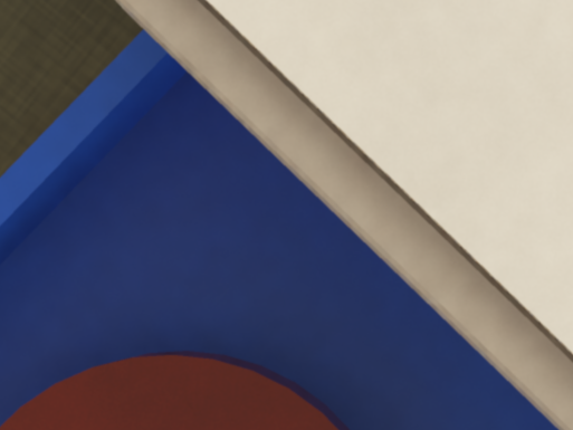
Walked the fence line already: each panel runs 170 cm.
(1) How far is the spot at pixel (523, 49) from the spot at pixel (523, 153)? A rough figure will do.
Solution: Looks like 2 cm.
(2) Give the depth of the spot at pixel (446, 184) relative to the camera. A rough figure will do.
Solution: Around 54 cm.
